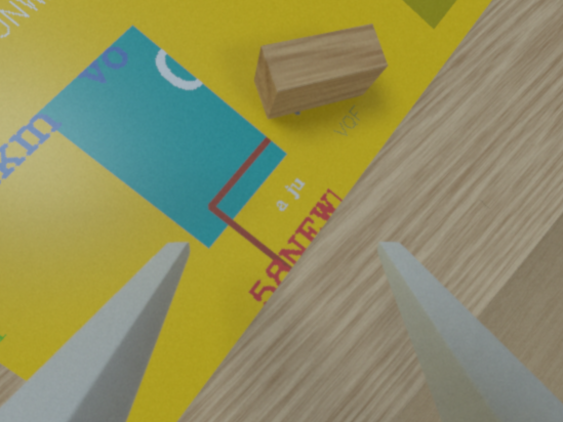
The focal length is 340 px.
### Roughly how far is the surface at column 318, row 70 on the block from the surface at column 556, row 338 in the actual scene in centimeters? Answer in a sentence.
Taking depth into account, the surface at column 318, row 70 on the block and the surface at column 556, row 338 are 120.7 cm apart.

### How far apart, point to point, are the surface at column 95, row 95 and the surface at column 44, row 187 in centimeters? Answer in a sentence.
A string stretched from the surface at column 95, row 95 to the surface at column 44, row 187 would measure 4.9 cm.

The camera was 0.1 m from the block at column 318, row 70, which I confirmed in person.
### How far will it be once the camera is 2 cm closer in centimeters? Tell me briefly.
That comes to 8 cm.

